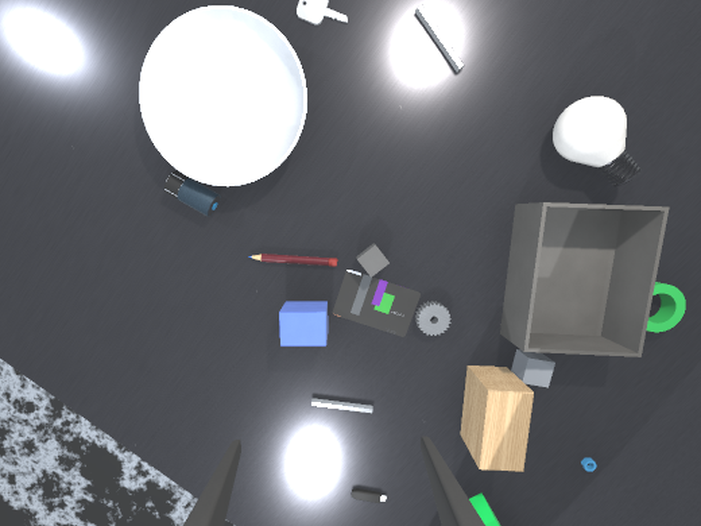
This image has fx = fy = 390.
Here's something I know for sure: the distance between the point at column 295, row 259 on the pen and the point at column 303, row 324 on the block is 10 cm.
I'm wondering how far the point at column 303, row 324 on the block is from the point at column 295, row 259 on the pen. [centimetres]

10 cm

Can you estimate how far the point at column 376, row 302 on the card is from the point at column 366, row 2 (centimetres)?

40.8 cm

